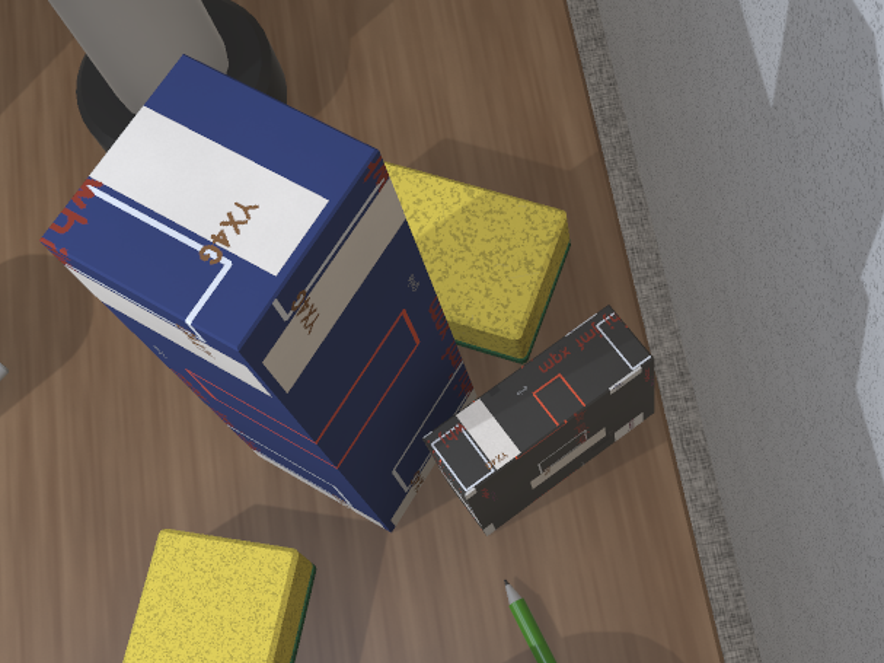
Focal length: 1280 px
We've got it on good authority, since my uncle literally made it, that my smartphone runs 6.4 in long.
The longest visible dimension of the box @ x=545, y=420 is 3.7 in.
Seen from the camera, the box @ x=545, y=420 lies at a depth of 19.4 in.
